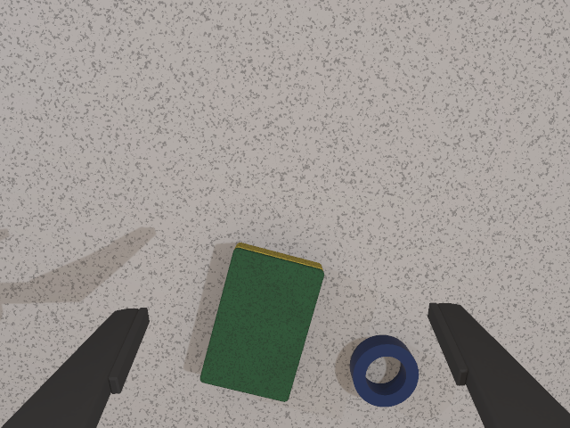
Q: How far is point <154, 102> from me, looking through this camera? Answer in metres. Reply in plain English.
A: The distance between the lens and point <154, 102> is 0.356 m.
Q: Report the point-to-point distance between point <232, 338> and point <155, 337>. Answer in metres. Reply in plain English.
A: The segment joining point <232, 338> and point <155, 337> has a length of 0.069 m.
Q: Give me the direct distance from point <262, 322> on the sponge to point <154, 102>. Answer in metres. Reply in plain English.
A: Between point <262, 322> on the sponge and point <154, 102>, the distance is 0.182 m.
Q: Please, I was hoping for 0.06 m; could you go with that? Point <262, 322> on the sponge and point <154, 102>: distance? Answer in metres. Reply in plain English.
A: In the real scene, point <262, 322> on the sponge and point <154, 102> are separated by 0.182 m, point to point.
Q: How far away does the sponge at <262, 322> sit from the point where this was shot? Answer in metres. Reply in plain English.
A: Along the camera's viewing axis, the sponge at <262, 322> is 0.351 m out.
